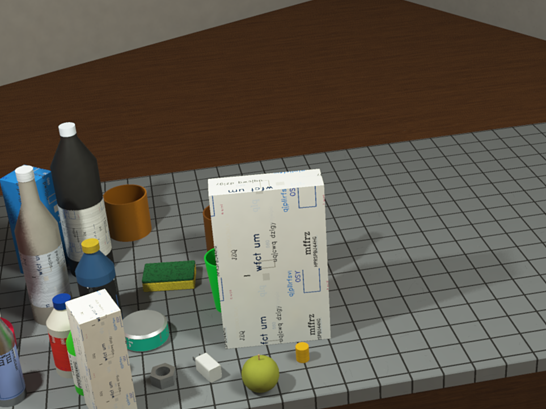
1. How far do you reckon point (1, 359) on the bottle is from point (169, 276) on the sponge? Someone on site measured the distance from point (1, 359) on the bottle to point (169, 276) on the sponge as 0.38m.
0.38m
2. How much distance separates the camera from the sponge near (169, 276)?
1.7m
